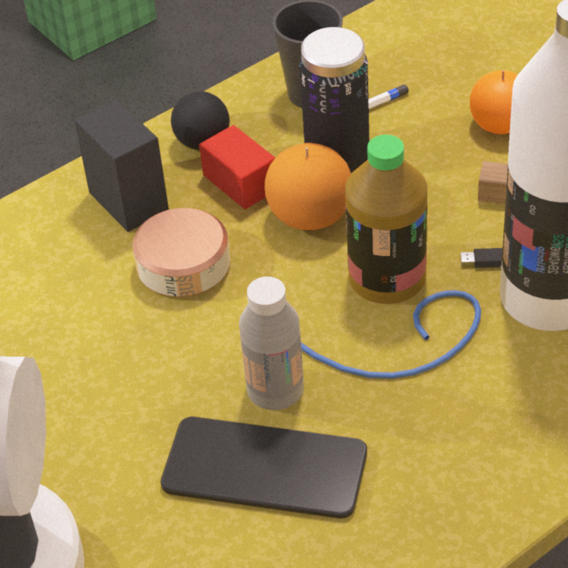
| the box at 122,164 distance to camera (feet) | 4.6 |
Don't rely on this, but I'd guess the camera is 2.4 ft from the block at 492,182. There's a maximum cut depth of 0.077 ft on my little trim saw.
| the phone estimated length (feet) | 0.5 |
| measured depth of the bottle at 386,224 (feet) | 4.3 |
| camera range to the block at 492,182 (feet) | 4.8 |
